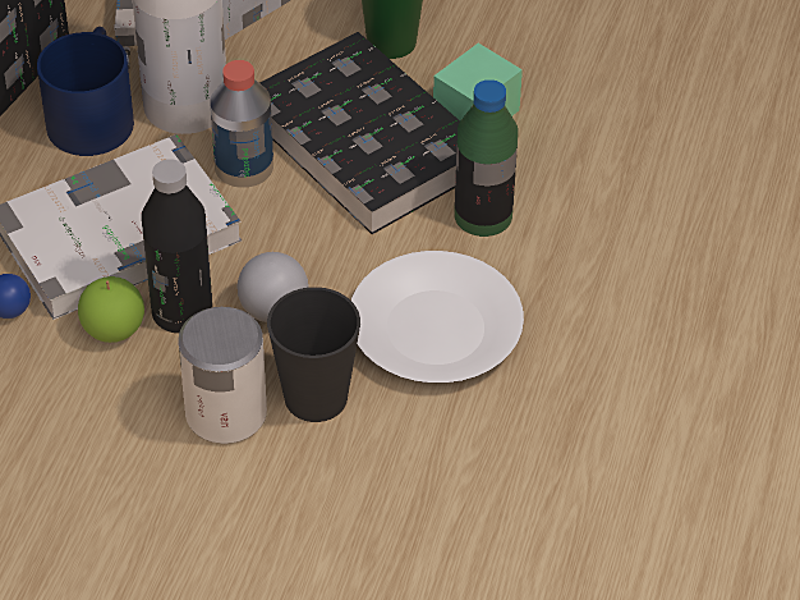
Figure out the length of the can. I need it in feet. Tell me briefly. Maybe 0.4 feet.
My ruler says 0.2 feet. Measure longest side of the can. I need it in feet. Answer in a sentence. It's 0.2 feet long.
